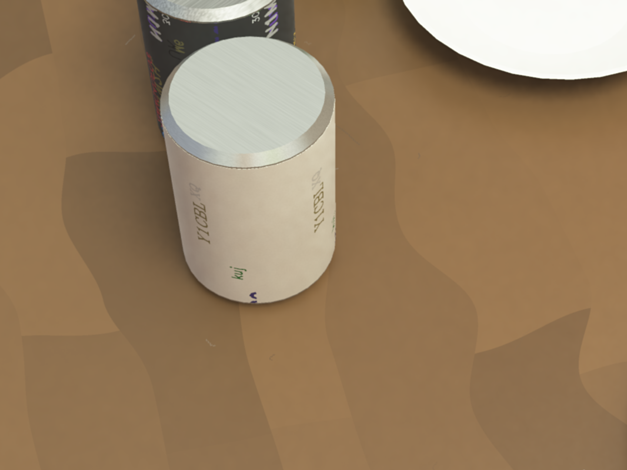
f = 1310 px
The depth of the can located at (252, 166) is 0.533 metres.
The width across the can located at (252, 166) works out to 0.072 metres.
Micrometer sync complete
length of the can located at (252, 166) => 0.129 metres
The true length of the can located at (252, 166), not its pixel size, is 0.129 metres.
